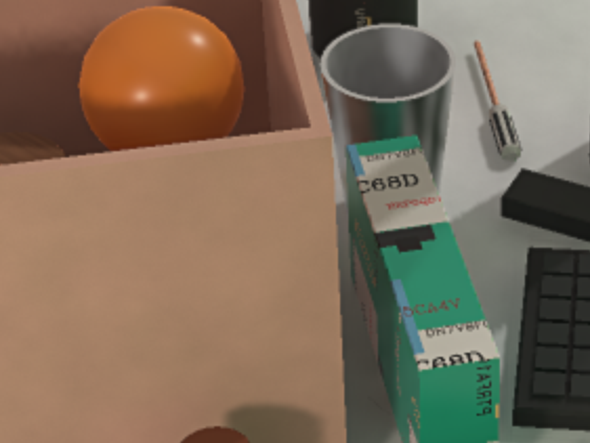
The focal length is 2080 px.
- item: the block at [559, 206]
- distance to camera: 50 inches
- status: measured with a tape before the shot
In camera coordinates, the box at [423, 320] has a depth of 42.2 inches.
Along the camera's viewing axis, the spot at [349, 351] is 47.4 inches out.
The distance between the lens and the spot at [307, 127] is 38.9 inches.
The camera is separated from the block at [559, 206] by 50 inches.
